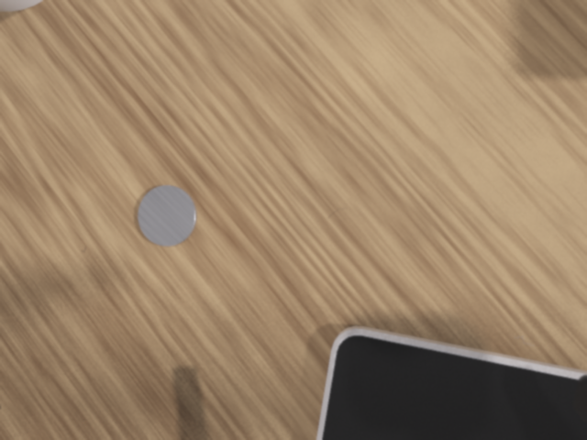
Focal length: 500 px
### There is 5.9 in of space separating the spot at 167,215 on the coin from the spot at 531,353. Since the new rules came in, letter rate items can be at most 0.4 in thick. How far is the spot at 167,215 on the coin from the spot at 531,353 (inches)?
5.9 in

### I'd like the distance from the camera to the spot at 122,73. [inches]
8.3 in

